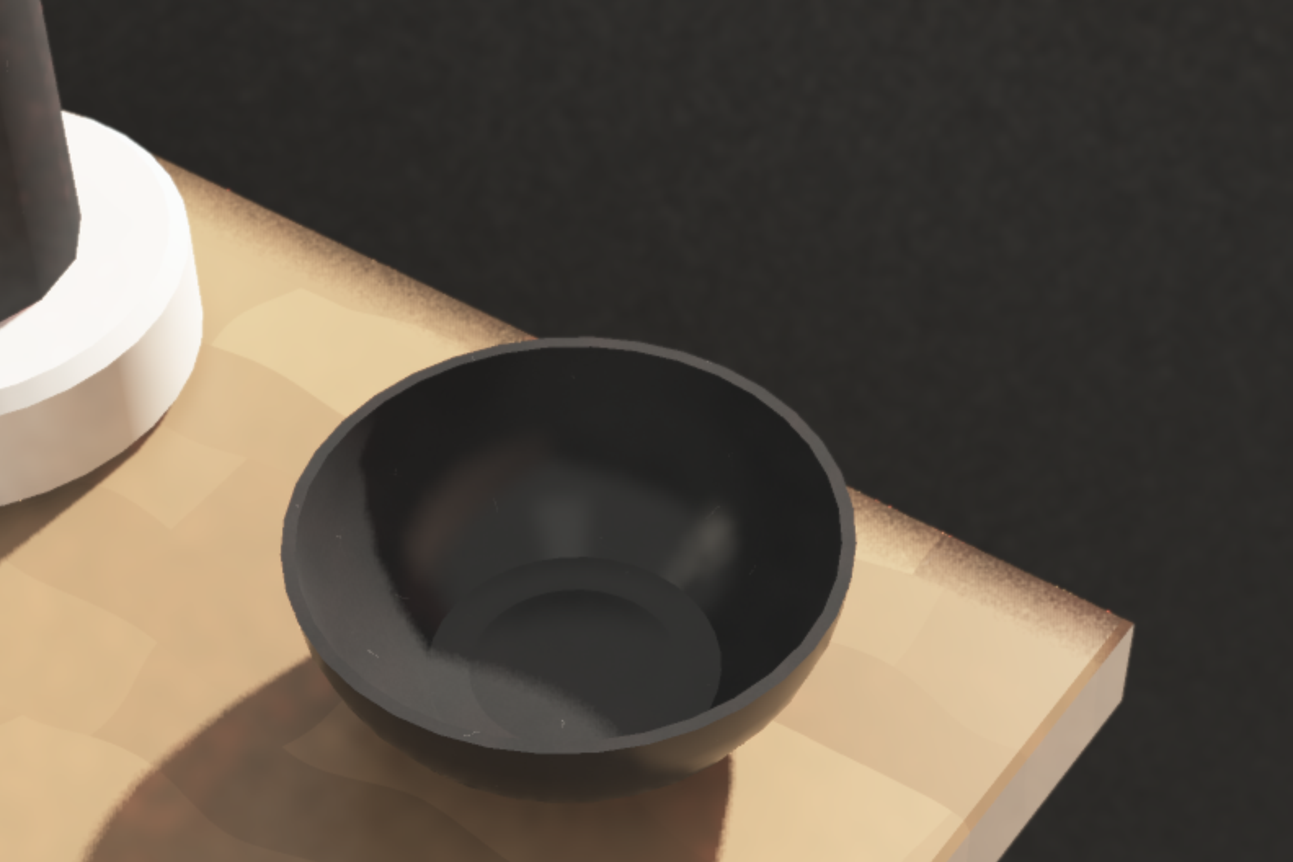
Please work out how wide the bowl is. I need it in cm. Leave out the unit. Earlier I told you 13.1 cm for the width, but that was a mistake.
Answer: 11.5
